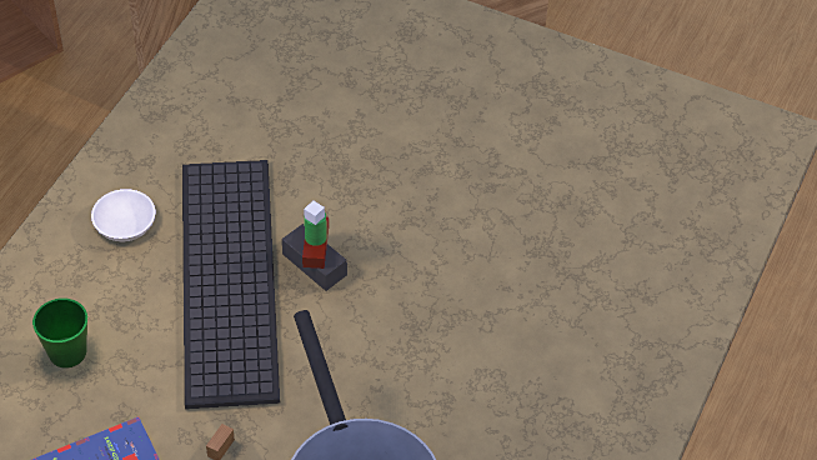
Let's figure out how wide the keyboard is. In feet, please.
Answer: 0.4 ft.
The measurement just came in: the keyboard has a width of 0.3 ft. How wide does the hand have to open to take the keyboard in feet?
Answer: 0.3 ft.
